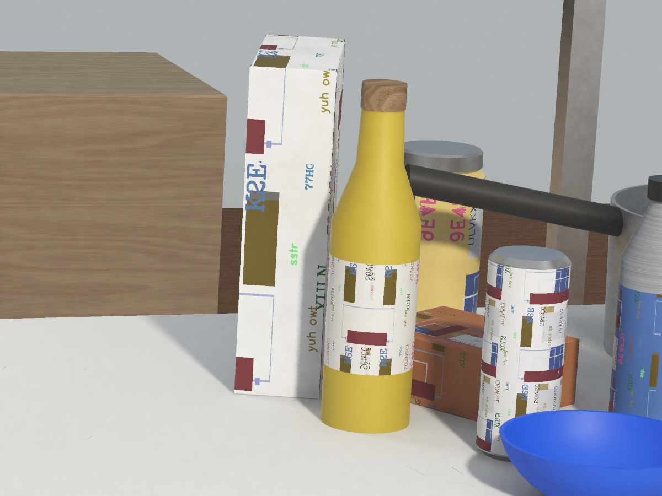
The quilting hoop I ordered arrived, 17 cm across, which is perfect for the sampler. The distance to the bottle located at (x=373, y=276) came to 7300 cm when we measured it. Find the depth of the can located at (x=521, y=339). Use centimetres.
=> 167 cm.
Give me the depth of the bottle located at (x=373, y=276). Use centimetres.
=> That 7300 cm doesn't fit this picture. I'd estimate 171 cm.
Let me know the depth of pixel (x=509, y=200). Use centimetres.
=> 192 cm.
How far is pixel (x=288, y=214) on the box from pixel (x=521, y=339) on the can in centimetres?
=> 21 cm.
